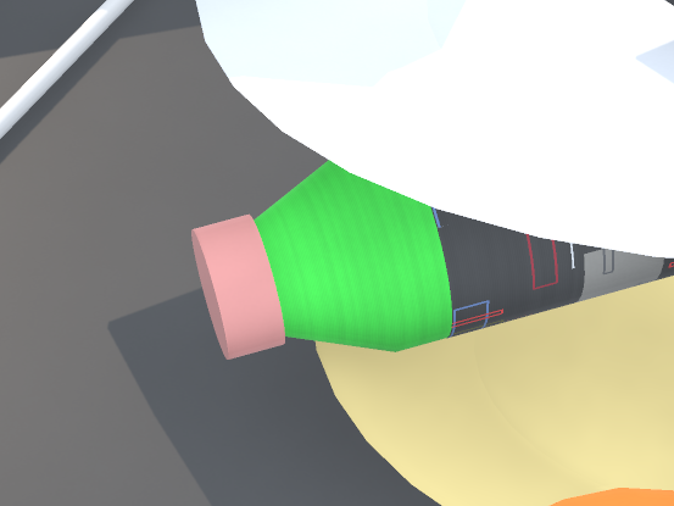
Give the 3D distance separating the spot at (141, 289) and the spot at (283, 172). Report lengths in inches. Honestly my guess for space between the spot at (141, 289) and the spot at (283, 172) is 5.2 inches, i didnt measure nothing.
about 2.3 inches

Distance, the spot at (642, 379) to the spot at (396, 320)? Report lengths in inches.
about 2.7 inches

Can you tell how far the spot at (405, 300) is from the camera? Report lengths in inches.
about 17.6 inches

